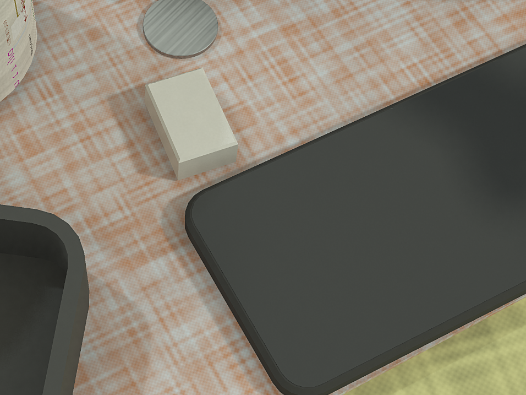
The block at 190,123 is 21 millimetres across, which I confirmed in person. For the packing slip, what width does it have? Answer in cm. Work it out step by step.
Real size = 2.1 cm (your figure)
There's nothing to calculate: the width is 2.1 cm.
